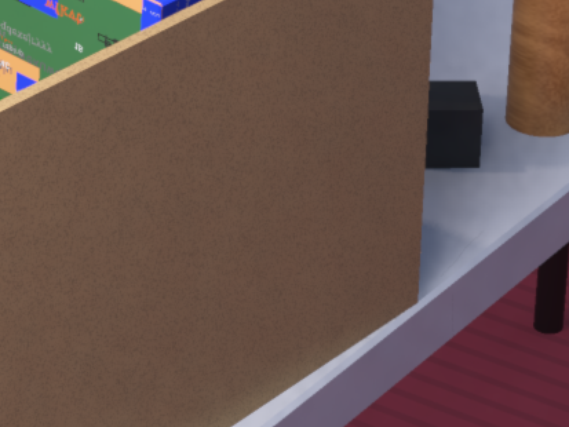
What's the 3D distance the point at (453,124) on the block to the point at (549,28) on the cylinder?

About 2.3 in

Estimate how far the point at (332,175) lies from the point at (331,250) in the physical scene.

About 1.2 in

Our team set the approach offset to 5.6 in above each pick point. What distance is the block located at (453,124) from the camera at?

About 43.9 in

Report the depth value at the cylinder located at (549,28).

About 44.4 in

